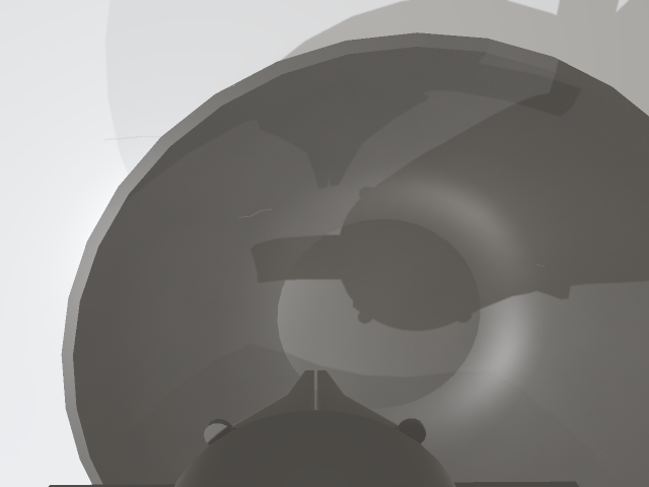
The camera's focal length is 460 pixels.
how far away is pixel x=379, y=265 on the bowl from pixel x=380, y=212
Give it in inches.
Looks like 0.8 in.
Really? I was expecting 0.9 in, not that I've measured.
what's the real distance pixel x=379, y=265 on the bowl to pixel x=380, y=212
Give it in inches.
Roughly 0.8 in in a straight line.
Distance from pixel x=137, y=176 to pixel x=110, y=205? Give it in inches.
Roughly 0.4 in.
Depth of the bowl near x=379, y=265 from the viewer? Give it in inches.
Maybe 7 in.
